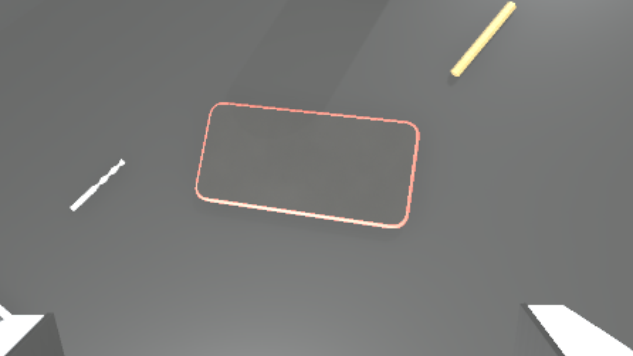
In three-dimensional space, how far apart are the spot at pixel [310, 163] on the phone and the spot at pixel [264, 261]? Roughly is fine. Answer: 8 centimetres
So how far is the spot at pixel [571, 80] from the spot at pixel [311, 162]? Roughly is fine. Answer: 19 centimetres
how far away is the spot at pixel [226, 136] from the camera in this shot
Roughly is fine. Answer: 34 centimetres
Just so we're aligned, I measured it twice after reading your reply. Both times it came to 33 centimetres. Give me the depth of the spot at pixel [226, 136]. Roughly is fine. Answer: 33 centimetres
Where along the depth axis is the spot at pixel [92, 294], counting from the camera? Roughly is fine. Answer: 34 centimetres
